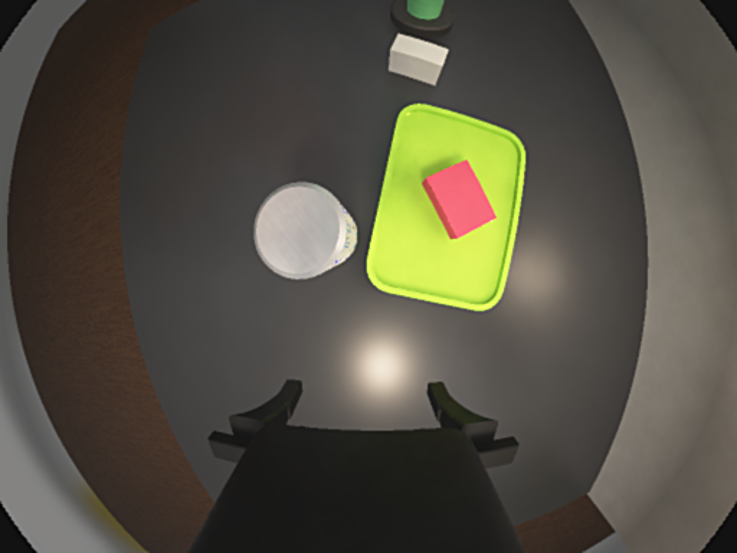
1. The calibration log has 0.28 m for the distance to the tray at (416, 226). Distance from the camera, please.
0.28 m
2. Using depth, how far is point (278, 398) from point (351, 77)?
0.335 m
